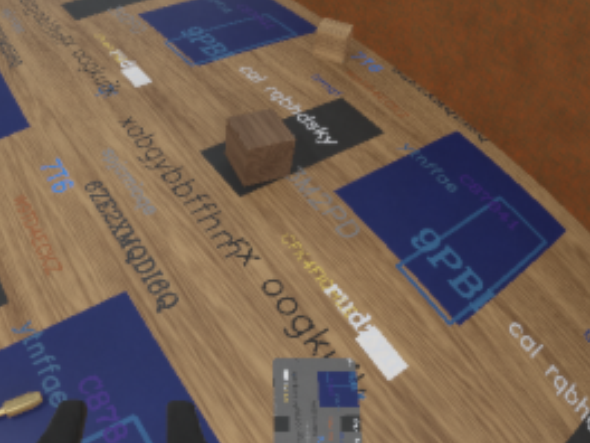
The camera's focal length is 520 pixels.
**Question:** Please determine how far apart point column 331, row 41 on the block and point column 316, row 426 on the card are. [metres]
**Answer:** 0.401

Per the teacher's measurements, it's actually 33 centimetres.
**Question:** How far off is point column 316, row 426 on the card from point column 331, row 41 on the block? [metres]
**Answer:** 0.33

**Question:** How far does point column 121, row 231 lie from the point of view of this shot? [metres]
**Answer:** 0.301

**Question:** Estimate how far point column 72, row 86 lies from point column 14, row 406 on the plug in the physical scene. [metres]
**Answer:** 0.278

